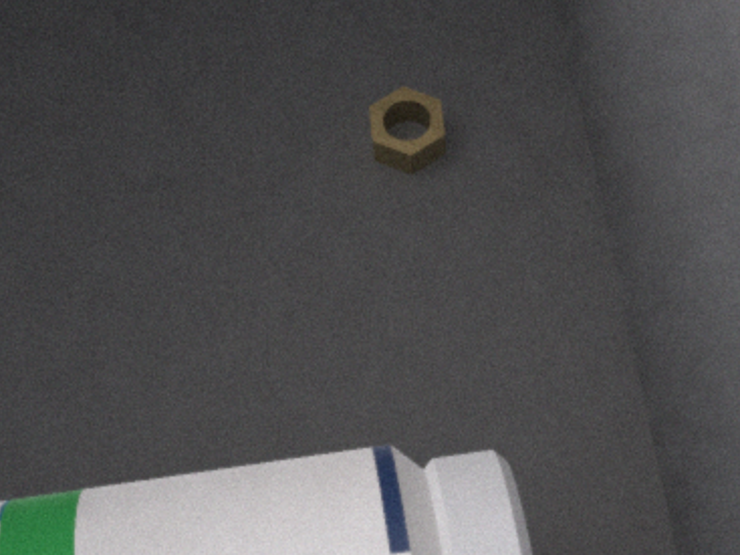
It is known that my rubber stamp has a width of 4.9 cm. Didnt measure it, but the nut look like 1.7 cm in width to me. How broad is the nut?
1.6 cm.
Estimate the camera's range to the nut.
52.4 cm.
